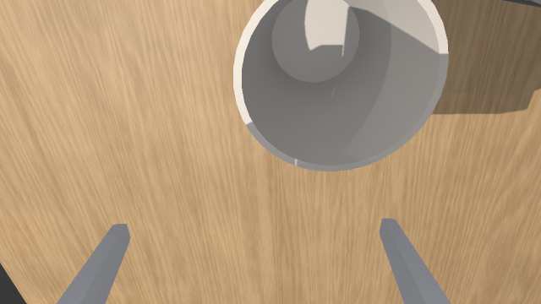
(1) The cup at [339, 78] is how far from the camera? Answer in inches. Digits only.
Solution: 7.6
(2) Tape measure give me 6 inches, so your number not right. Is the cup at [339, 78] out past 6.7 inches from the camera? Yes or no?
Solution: no
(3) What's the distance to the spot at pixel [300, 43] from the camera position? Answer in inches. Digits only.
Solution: 5.8
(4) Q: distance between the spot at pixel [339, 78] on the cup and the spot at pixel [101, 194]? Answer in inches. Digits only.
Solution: 5.6
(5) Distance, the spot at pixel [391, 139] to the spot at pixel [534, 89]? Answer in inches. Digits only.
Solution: 4.1
